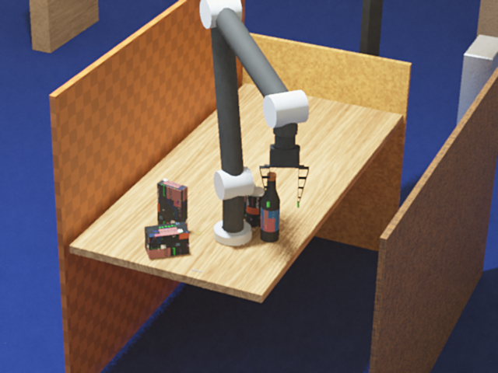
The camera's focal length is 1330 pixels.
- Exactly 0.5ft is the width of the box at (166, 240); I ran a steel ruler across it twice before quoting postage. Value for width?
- 0.5ft
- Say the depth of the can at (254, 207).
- Around 15.8ft
